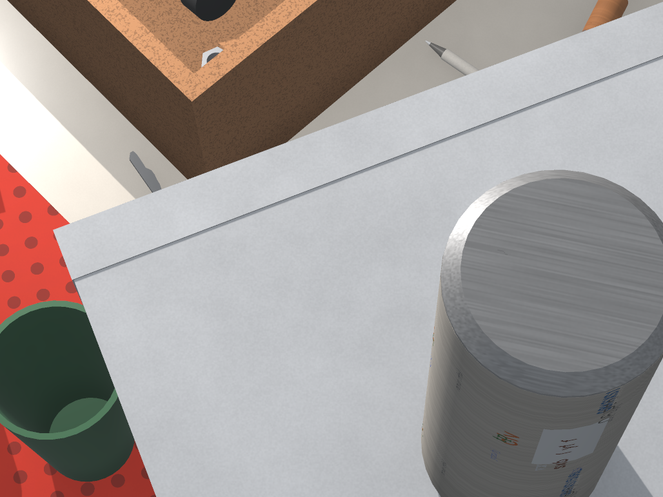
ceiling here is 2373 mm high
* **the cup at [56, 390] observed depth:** 832 mm
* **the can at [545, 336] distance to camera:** 341 mm
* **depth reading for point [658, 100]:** 514 mm
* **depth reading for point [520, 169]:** 505 mm
